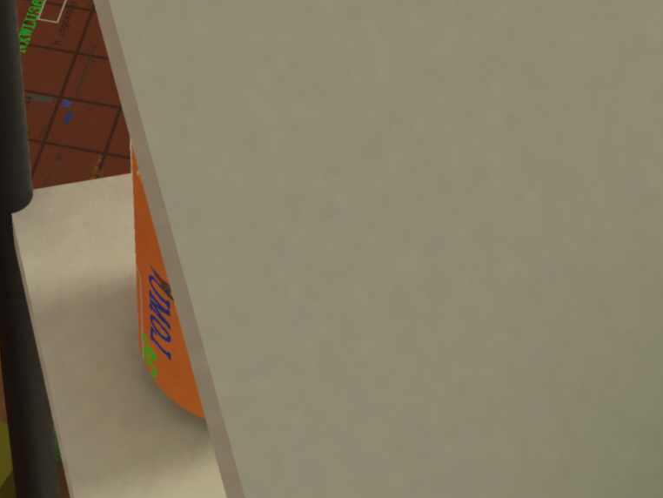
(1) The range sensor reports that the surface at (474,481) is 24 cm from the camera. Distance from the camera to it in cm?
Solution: 24 cm
